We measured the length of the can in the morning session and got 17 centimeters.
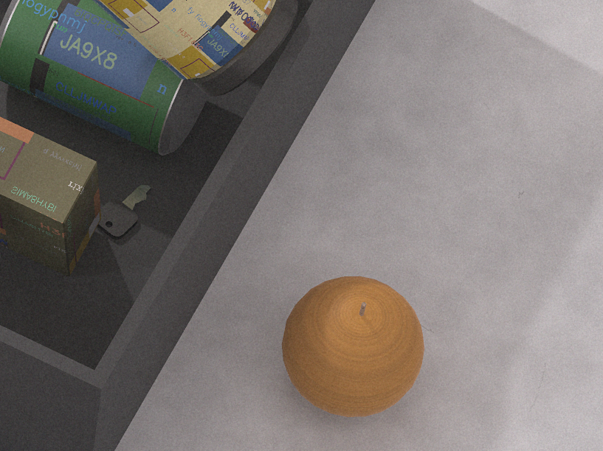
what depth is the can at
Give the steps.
Physical span: about 17.0 cm (given)
Edge pixels: (8, 7), (177, 148)
Apparent span = sqrt((177 - 8)^2 + (148 - 7)^2) = 220 px
Focal length: about 3500 px
Distance = focal length * physical span / apparent span = 3500 * 17.0 / 220 = 270.5 cm
